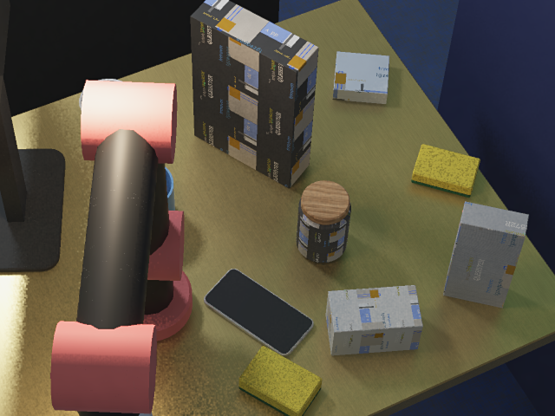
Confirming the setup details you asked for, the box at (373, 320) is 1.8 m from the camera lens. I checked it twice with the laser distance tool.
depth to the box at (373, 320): 1.8 m
